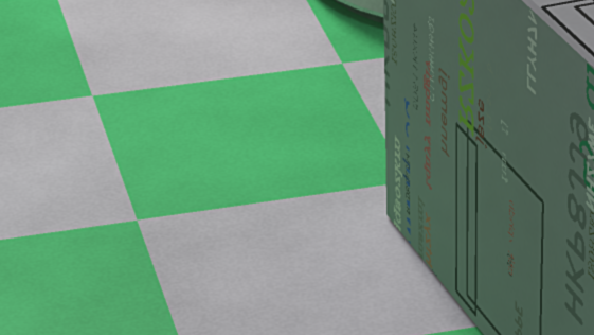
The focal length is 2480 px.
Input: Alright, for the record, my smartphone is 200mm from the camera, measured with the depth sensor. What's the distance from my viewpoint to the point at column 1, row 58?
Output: ~568mm
